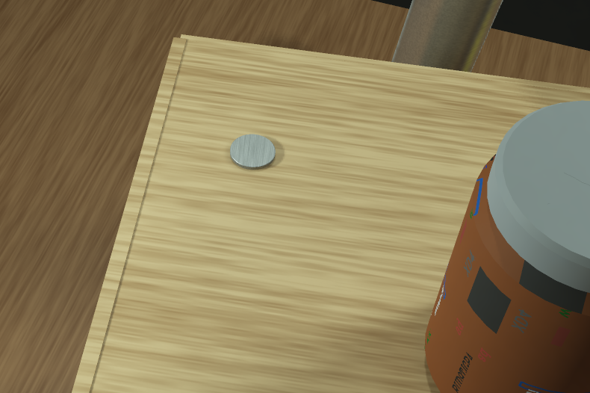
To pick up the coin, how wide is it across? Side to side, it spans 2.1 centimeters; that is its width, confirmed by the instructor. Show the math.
True span ≈ 2.1 cm (as stated)
There's nothing to calculate: the width is 2.1 cm.
